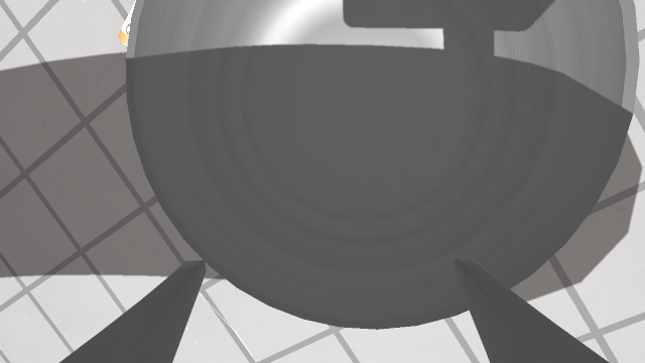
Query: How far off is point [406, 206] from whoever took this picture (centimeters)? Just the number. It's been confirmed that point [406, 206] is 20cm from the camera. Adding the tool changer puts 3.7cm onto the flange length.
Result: 20
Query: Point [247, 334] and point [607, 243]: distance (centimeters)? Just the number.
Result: 22.5
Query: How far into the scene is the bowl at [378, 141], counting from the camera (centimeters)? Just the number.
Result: 19.7
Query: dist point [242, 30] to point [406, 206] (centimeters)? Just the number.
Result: 13
